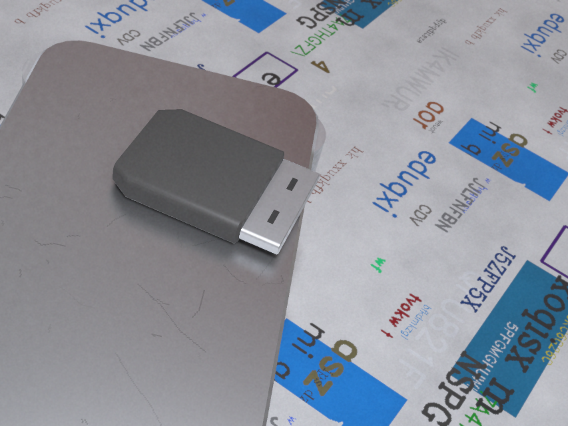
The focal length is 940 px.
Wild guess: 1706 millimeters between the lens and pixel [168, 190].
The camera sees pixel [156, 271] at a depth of 251 millimeters.
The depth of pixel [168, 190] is 260 millimeters.
